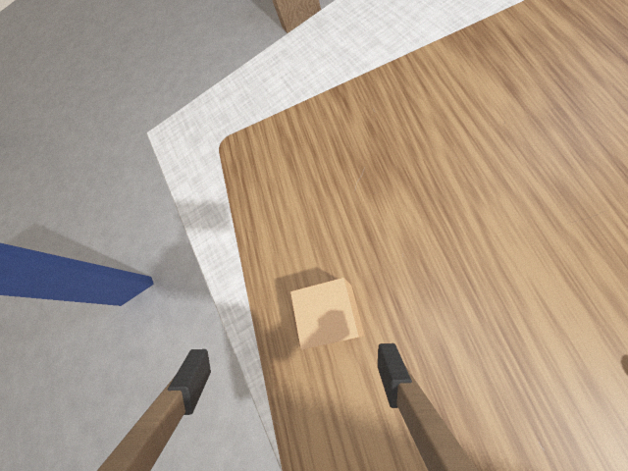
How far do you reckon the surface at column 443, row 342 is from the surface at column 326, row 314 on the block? Around 0.09 m.
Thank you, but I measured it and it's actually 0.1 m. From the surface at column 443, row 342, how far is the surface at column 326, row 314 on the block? You said it's 0.1 m.
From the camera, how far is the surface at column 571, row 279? 0.22 m.
